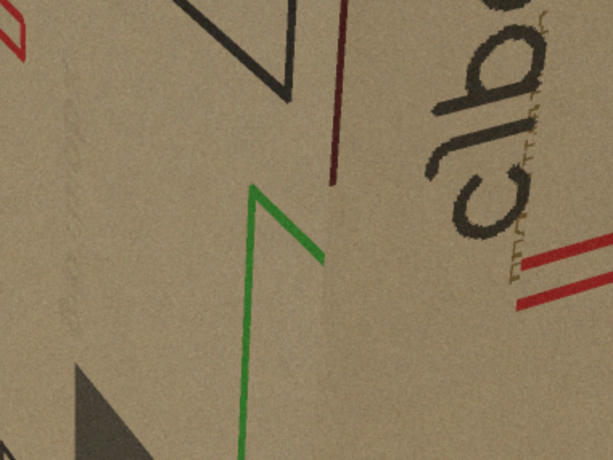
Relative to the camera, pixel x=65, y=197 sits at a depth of 220 mm.
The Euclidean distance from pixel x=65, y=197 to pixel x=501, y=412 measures 49 mm.
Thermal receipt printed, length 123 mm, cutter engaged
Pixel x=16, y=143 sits 228 mm from the camera.
